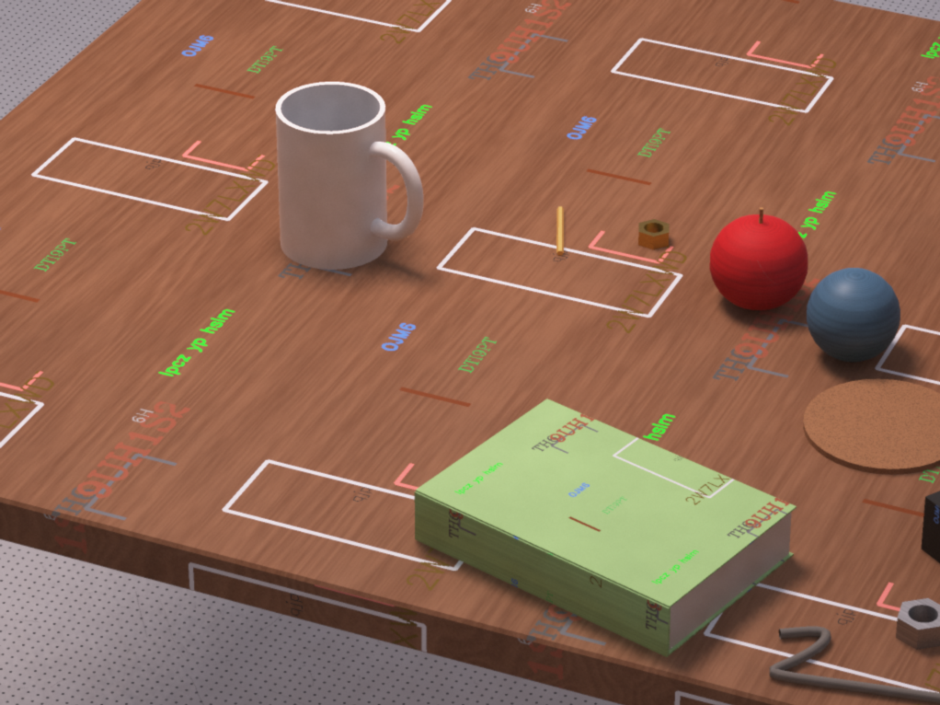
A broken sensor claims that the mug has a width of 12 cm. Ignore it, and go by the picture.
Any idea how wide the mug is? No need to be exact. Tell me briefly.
Approximately 9 cm.
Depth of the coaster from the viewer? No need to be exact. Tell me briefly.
I'd say 207 cm.
